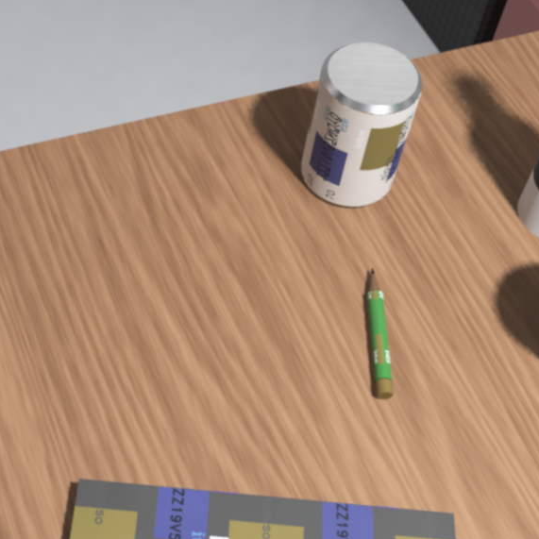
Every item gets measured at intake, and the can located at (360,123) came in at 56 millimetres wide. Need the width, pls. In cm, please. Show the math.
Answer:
Physical size = 5.6 cm (your figure)
There's nothing to calculate: the width is 5.6 cm.
